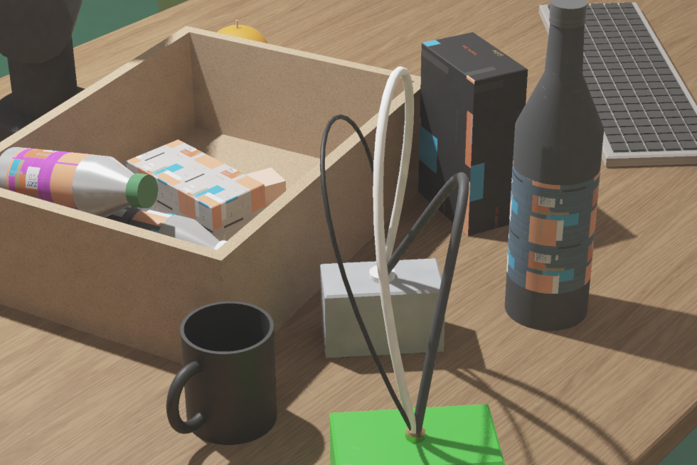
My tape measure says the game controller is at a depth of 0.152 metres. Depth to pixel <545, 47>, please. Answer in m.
about 1.903 metres
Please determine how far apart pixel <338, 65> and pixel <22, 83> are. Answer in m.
about 0.35 metres
